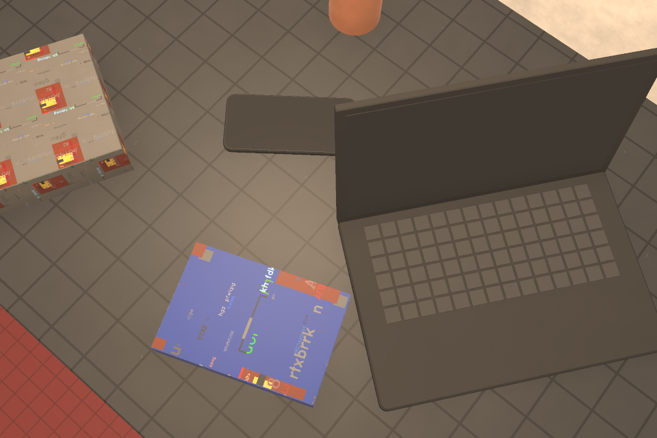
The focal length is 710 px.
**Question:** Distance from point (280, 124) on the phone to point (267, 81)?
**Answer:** about 7cm

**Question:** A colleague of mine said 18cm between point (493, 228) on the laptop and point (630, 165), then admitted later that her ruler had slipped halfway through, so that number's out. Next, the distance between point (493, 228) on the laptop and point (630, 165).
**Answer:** about 19cm

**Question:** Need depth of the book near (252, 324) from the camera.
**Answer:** about 74cm

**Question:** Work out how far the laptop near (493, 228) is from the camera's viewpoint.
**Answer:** about 79cm

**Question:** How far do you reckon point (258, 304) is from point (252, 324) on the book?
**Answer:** about 2cm

